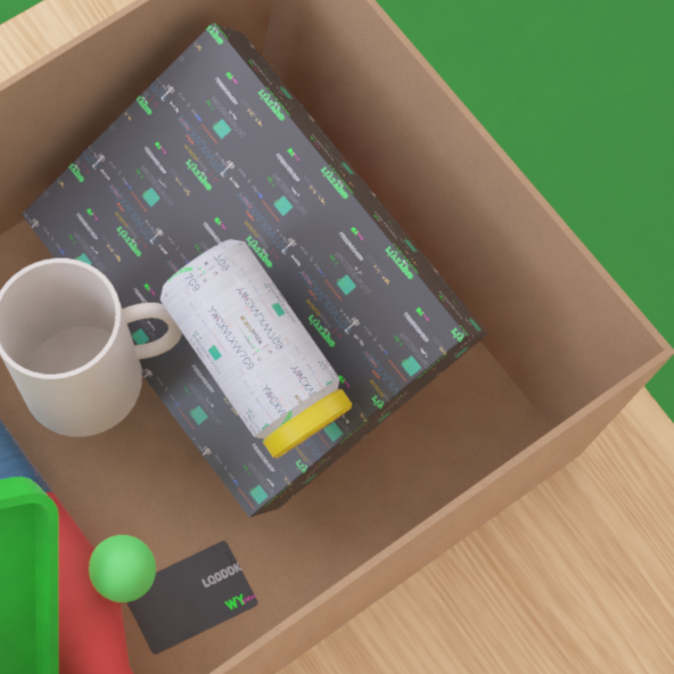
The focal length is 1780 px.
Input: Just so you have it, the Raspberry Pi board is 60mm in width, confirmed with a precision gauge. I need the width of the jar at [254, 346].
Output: About 66mm.
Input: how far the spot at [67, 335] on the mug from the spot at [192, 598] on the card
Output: About 211mm.
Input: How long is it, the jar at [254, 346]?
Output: About 135mm.
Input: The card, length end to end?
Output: About 86mm.
